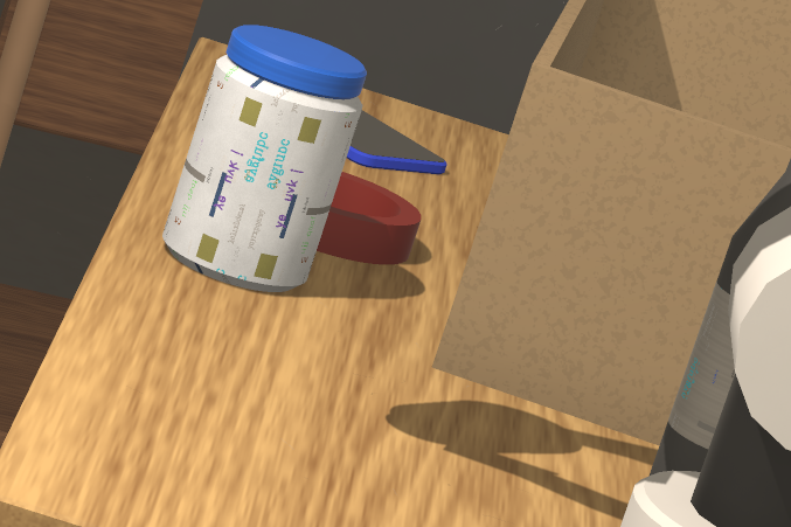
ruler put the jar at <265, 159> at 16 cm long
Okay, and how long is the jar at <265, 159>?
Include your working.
Actual span ≈ 16.0 cm (given)
No estimate is needed, so the answer is 16.0 cm.
